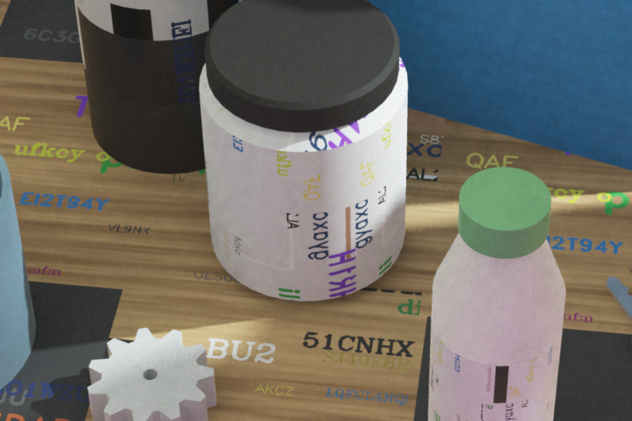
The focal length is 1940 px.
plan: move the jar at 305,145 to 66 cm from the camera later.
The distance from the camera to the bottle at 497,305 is 64.1 cm.
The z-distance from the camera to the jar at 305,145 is 72.9 cm.
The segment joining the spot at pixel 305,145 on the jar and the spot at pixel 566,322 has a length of 13.7 cm.
